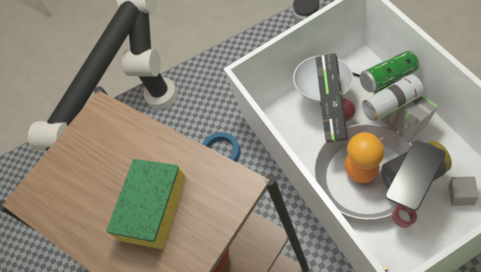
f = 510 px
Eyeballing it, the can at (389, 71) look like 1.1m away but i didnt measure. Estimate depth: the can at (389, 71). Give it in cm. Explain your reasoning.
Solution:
Actual size ≈ 14.1 cm
Edge pixels: (361, 84), (417, 57)
Size in the image = √((417 - 361)² + (84 - 57)²) = 62 px
Distance from the camera = focal length × actual size / size in the image = 510 × 14.1 / 62 = 116.0 cm
